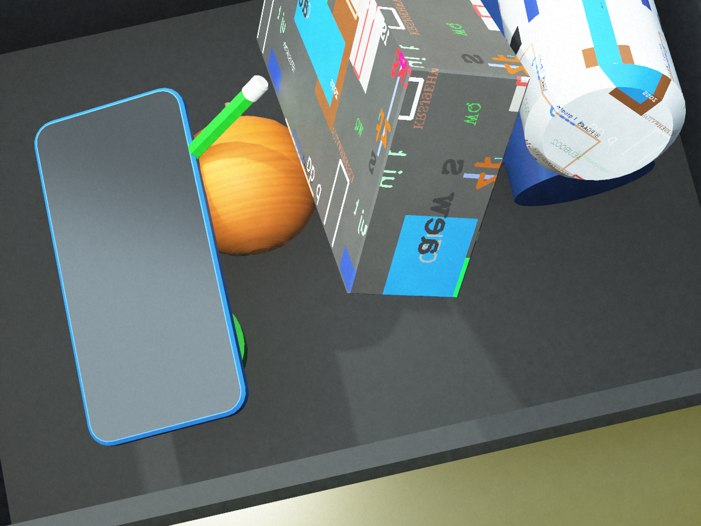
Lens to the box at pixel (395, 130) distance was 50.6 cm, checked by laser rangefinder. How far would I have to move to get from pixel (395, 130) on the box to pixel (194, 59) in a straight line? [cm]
Pixel (395, 130) on the box and pixel (194, 59) are 31.6 cm apart.
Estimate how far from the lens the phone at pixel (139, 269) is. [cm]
The camera sees the phone at pixel (139, 269) at a depth of 69.7 cm.
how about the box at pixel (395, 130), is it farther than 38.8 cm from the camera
yep
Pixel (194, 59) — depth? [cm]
The range from the camera to pixel (194, 59) is 79.5 cm.
